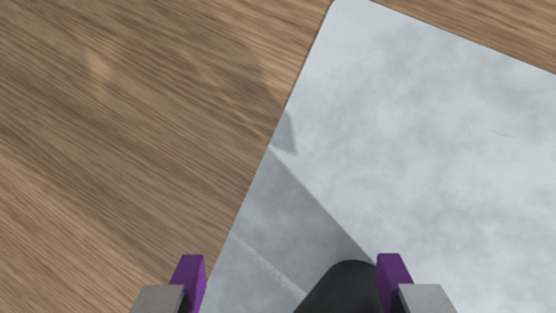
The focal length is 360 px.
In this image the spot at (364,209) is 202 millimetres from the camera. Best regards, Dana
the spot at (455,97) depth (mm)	179
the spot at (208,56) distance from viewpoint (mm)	222
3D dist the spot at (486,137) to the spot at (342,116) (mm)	72
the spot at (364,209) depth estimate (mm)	202
